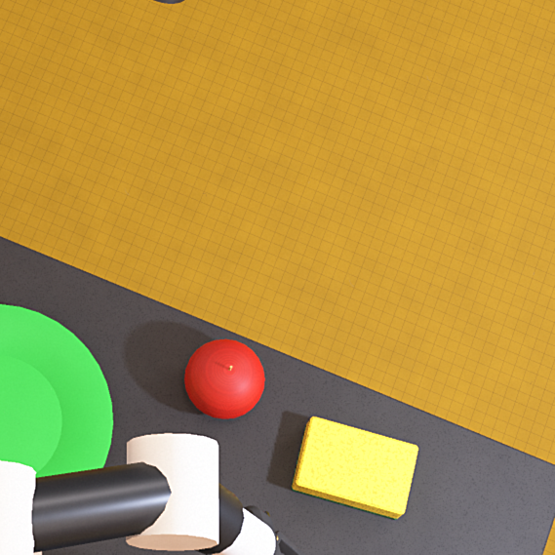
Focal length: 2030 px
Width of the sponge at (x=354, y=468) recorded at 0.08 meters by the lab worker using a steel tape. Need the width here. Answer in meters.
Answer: 0.08 meters
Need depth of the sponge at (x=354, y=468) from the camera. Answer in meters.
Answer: approx. 2.1 meters
